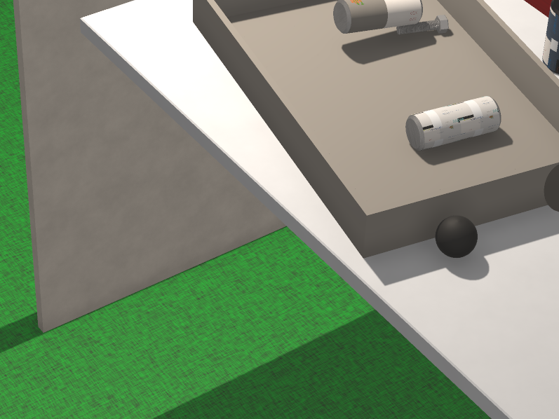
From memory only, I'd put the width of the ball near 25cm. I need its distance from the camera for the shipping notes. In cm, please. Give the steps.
Real size ~ 5.5 cm
Opposite edges: (438, 245), (475, 227)
Size in the image = sqrt((475 - 438)**2 + (245 - 227)**2) = 41 px
Focal length ~ 1690 px
Distance from the camera = focal length * real size / size in the image = 1690 * 5.5 / 41 = 226.7 cm
